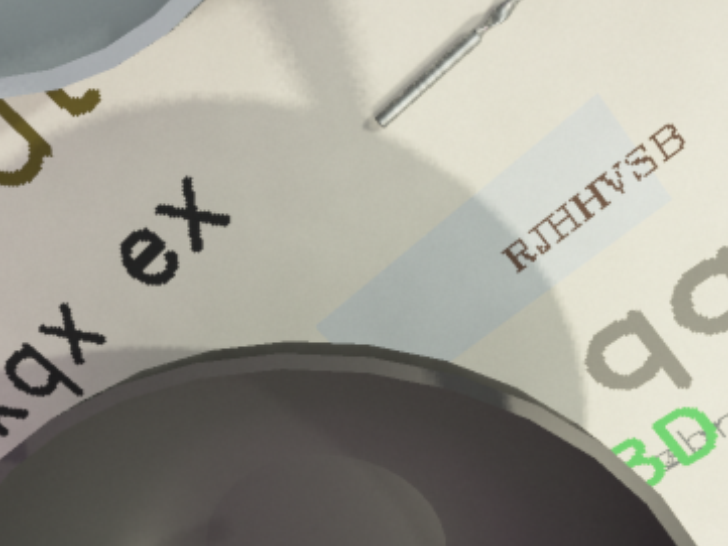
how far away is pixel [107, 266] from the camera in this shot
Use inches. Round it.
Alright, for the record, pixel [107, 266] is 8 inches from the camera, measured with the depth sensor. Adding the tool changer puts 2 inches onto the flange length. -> 8 inches
